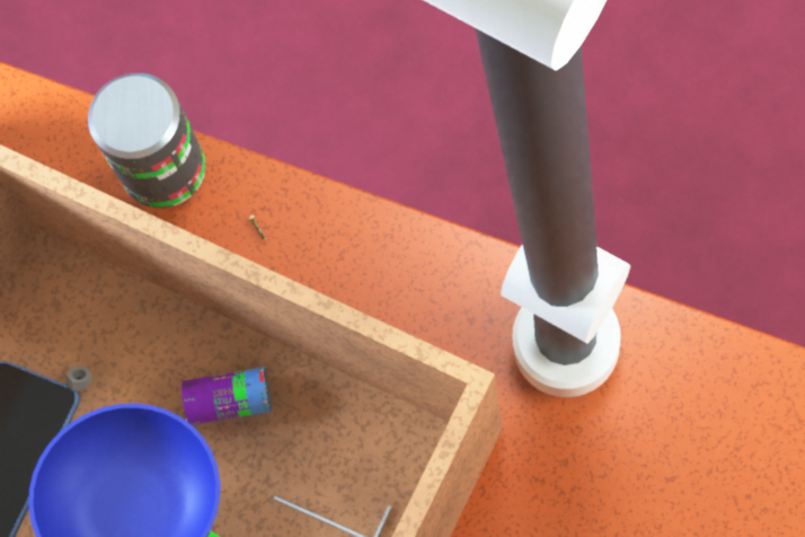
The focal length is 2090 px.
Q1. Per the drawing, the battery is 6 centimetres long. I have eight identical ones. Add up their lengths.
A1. That would be 48 centimetres.

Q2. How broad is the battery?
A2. 3 centimetres wide.

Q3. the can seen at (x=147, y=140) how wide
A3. 6 centimetres

